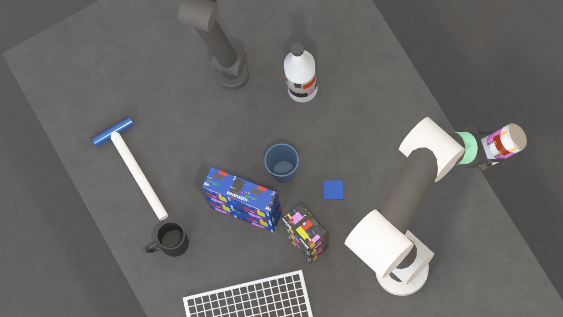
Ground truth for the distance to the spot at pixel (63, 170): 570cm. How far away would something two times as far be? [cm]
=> 1140cm
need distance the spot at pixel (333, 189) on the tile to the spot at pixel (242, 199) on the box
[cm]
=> 36cm
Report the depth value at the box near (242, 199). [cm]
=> 451cm
